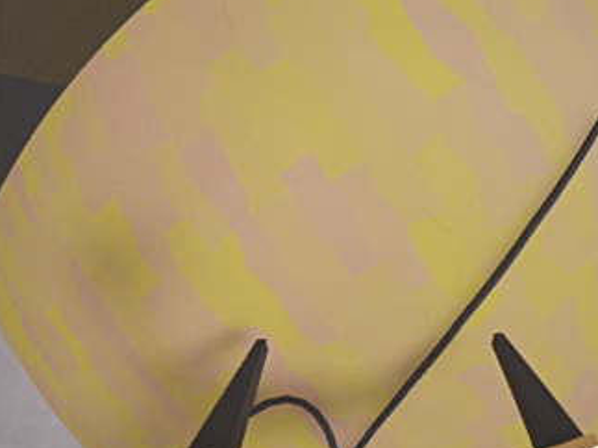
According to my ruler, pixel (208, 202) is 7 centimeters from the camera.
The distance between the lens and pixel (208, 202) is 7 centimeters.
